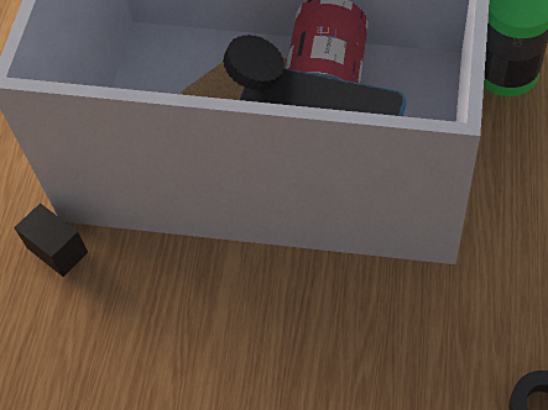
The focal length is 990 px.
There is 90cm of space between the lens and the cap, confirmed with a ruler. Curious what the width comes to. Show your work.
Depth ≈ 90.0 cm (given)
Edge pixels: (226, 49), (279, 75)
Span in the image = √((279 - 226)² + (75 - 49)²) = 59 px
True span = depth · span in the image / focal length = 90.0 · 59 / 990 = 5.4 cm
